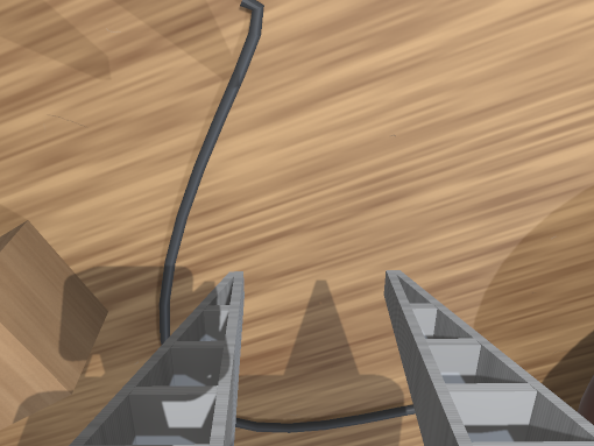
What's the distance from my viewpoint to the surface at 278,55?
208 millimetres
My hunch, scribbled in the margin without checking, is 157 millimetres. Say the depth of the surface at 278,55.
208 millimetres
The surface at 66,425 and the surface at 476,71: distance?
250 millimetres
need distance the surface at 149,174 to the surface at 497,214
142 millimetres
